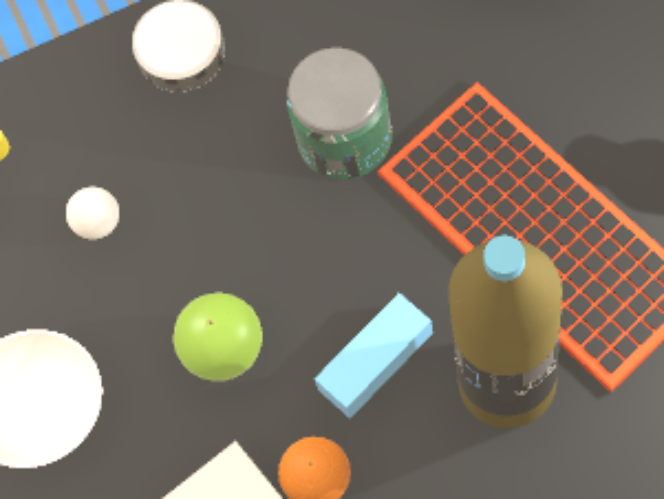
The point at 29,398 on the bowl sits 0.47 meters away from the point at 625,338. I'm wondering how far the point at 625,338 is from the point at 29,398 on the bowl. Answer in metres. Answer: 0.47 meters
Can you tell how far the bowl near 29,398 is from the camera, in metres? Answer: 1.42 meters
